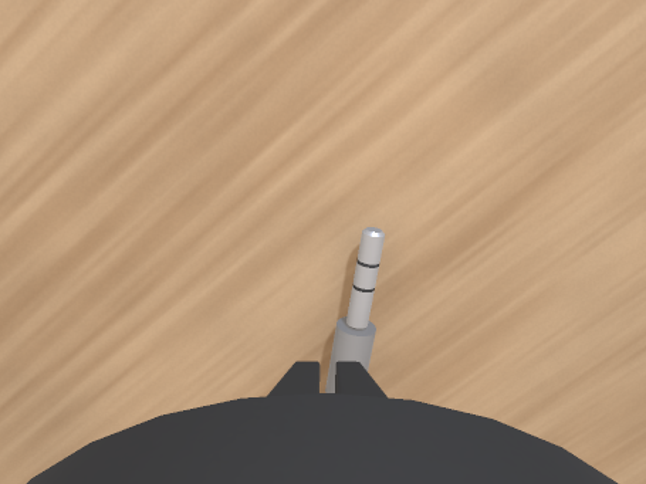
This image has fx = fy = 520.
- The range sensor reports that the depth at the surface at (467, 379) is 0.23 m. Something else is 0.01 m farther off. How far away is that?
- 0.24 m.
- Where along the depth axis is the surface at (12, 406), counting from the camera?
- 0.224 m.
